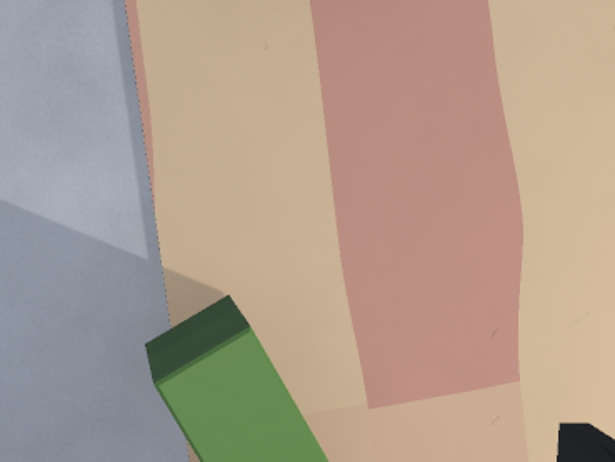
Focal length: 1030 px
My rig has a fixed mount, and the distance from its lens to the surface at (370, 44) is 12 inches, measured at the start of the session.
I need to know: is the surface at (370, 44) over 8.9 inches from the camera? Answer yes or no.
yes
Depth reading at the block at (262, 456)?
10.5 inches
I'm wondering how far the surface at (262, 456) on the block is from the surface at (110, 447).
2.4 inches
